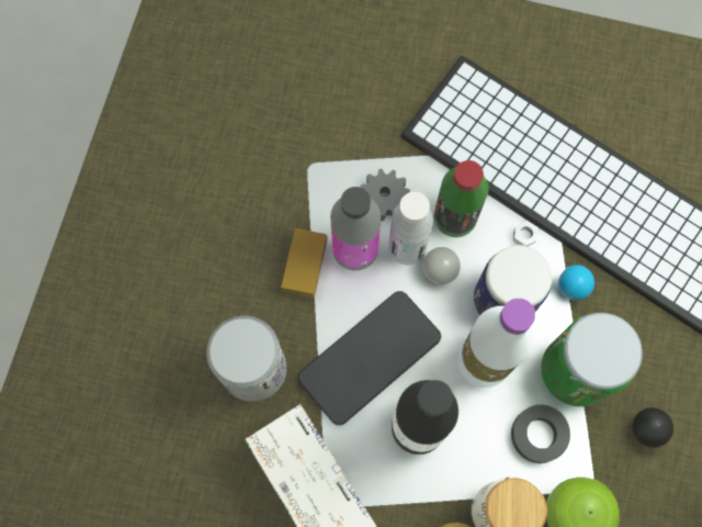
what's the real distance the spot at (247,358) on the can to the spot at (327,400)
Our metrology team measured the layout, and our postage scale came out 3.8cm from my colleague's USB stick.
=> 13cm.
